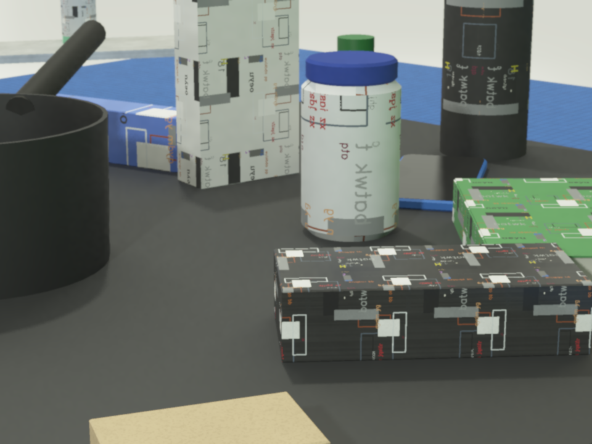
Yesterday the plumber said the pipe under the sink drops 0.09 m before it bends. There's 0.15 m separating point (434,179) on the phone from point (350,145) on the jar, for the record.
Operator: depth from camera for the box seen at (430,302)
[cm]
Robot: approximately 57.5 centimeters
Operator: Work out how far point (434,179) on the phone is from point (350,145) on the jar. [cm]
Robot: 15 centimeters
